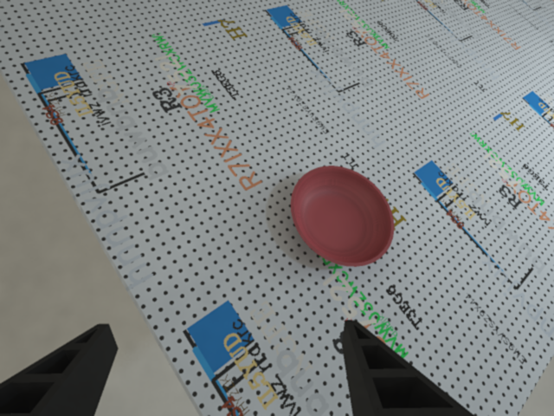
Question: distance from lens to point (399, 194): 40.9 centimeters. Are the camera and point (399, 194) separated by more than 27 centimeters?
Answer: Yes.

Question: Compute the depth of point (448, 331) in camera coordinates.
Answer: 34.2 centimeters.

